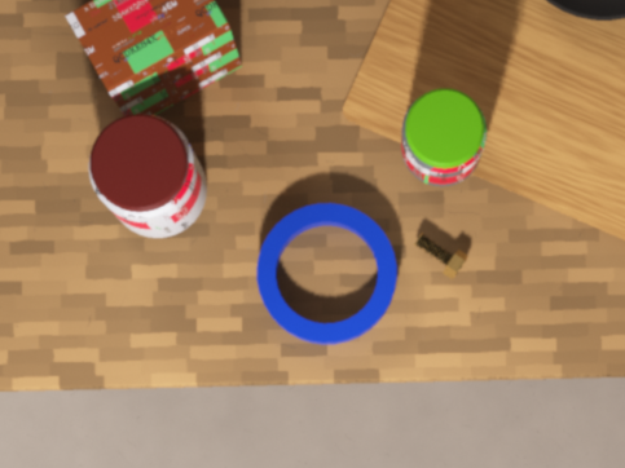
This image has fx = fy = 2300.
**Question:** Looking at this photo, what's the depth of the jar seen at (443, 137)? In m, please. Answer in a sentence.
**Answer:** The depth at the jar seen at (443, 137) is 1.64 metres.

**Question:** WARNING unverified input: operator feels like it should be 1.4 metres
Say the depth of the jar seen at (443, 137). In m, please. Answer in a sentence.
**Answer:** The camera is separated from the jar seen at (443, 137) by 1.64 metres.

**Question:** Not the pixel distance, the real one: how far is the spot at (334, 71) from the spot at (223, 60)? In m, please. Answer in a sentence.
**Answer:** The spot at (334, 71) and the spot at (223, 60) are 0.1 metres apart.

